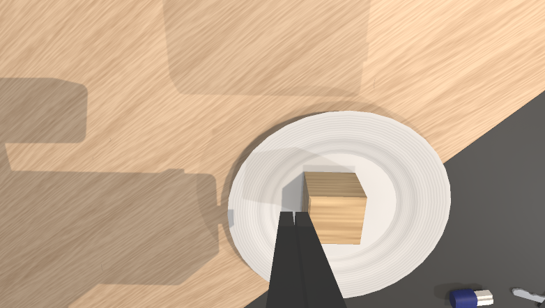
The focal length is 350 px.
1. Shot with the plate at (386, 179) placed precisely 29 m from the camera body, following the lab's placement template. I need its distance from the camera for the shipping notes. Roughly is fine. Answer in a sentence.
It looks closer to 29 centimeters, so I'd double-check that 29 m.
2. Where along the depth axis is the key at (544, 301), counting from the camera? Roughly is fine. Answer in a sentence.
It's about 35 centimeters away.
